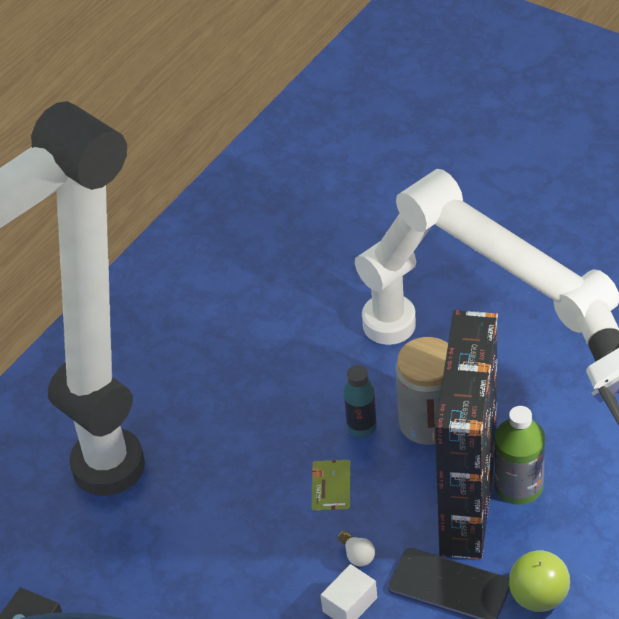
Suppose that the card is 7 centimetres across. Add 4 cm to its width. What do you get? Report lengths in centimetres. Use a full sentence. That would be 11 cm.
